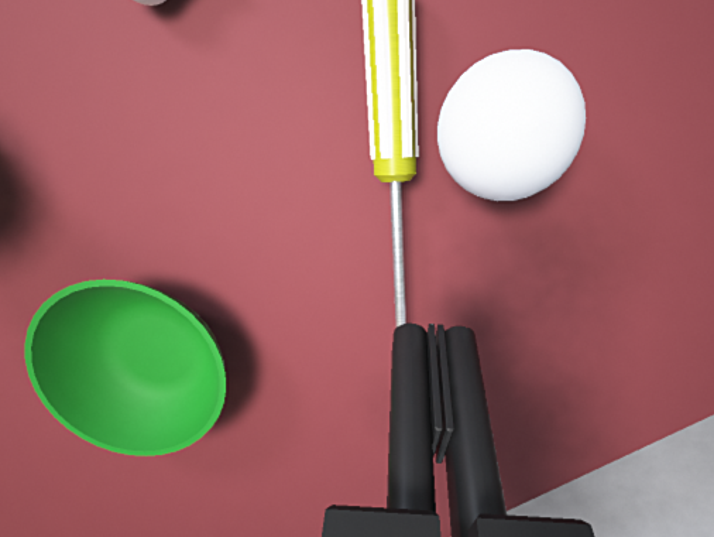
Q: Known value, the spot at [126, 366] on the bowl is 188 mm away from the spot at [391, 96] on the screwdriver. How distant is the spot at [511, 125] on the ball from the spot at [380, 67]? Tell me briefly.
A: It comes to 58 mm.
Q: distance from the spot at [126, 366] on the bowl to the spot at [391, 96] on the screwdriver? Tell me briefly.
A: Straight line: 188 mm.
